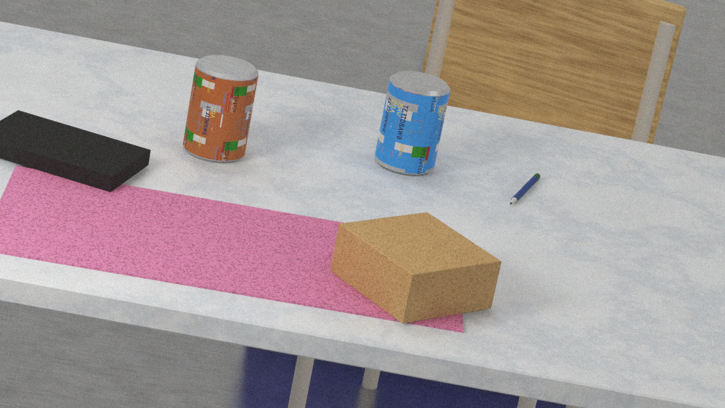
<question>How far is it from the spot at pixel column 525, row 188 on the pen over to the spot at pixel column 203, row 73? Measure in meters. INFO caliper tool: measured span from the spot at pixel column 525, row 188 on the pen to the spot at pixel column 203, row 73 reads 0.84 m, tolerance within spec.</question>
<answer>0.84 m</answer>
